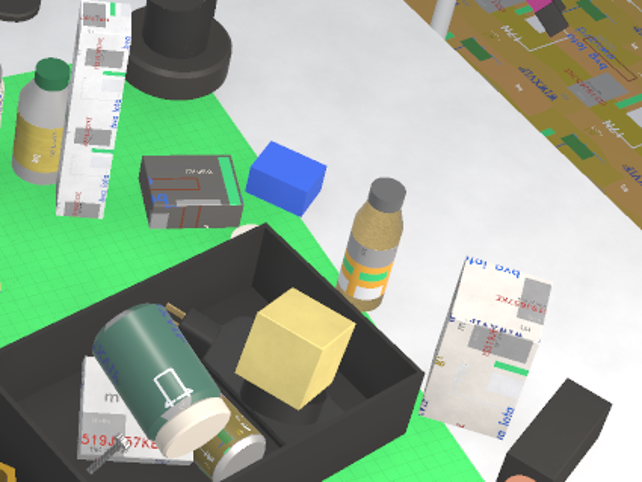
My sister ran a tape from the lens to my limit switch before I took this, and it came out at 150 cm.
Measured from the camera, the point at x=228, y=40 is 203 cm away.
